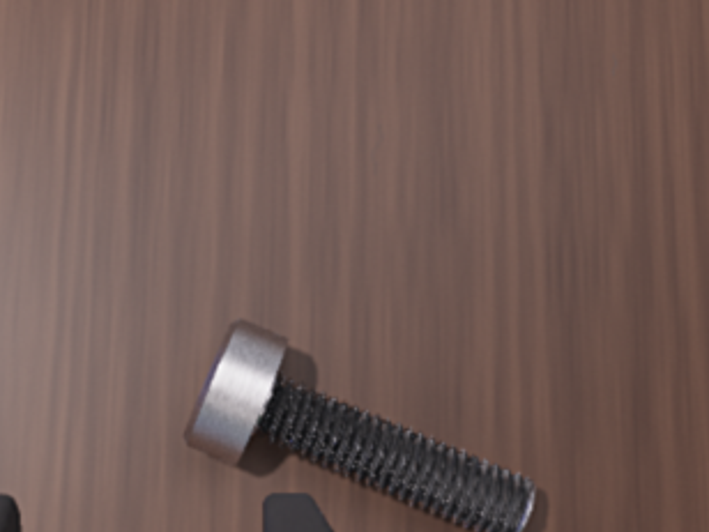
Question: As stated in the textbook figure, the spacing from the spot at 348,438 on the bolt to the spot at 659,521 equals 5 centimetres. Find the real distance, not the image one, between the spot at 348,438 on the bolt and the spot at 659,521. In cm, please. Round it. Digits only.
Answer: 5

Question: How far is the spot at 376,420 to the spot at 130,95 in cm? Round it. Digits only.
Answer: 6

